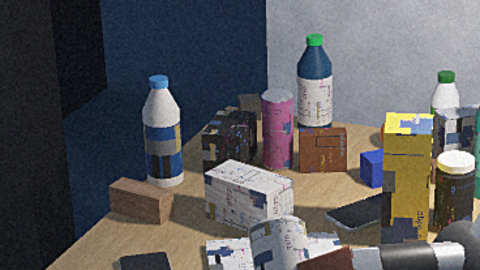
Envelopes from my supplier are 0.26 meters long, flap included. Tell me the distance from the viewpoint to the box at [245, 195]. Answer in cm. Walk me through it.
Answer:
Actual span ≈ 14.7 cm
Endpoints: (203, 183), (292, 213)
Apparent span = √((292 - 203)² + (213 - 183)²) = 94 px
Focal length ≈ 1210 px
Depth = focal length × actual span / apparent span = 1210 × 14.7 / 94 = 189.2 cm
